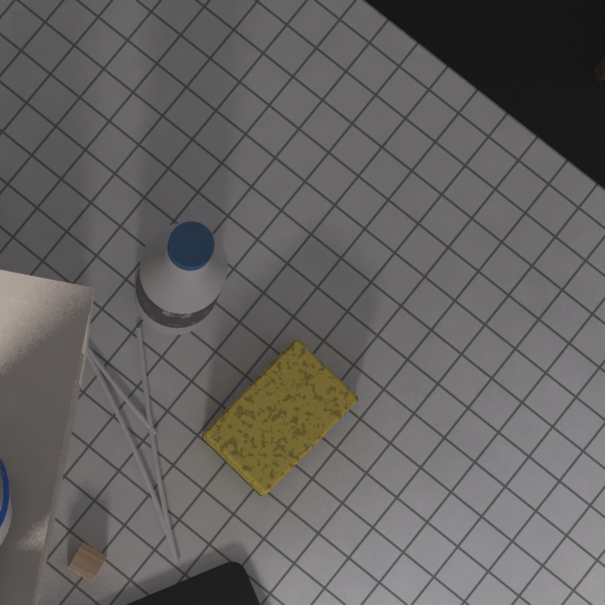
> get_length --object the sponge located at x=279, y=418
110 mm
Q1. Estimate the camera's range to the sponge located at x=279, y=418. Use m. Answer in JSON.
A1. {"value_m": 2.06}

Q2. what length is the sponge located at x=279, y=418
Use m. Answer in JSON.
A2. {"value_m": 0.11}

